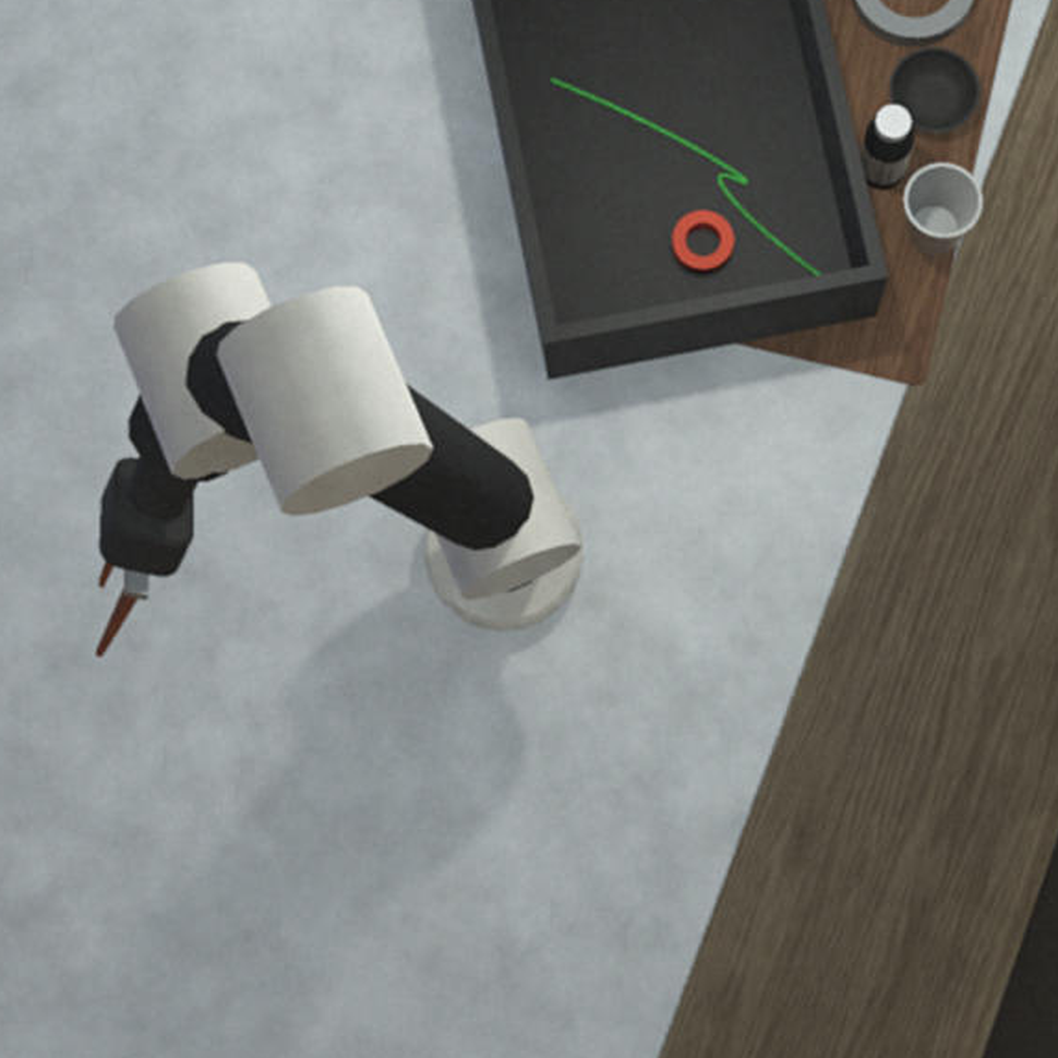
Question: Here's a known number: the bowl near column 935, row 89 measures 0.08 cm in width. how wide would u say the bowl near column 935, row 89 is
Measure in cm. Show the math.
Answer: 0.08 cm can't be right, so I'll go by the picture.
Distance from the camera ≈ 264.7 cm
Edge pixels: (905, 56), (965, 121)
Span in pixels = √((965 - 905)² + (121 - 56)²) = 88 px
Focal length ≈ 2910 px
Actual span = distance from the camera × span in pixels / focal length = 264.7 × 88 / 2910 = 8.0 cm
